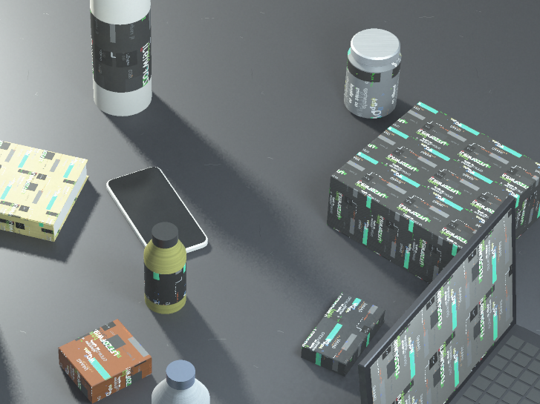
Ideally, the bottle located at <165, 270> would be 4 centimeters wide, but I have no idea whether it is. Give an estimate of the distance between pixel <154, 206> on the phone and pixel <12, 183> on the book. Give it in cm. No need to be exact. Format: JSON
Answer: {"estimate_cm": 18}
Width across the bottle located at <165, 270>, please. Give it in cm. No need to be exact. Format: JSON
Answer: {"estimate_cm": 5}
